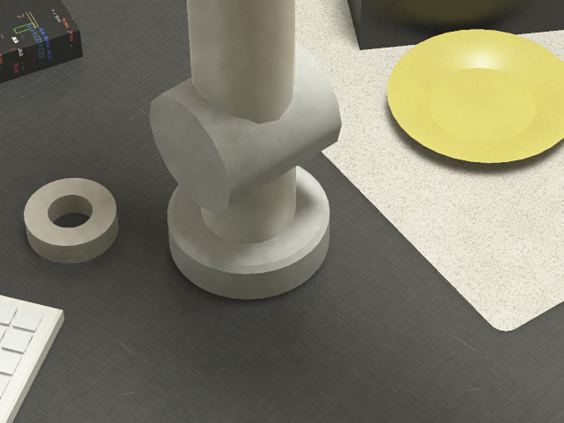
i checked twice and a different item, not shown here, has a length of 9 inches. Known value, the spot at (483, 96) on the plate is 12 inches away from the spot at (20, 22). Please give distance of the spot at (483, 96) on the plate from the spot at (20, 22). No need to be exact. 12 inches
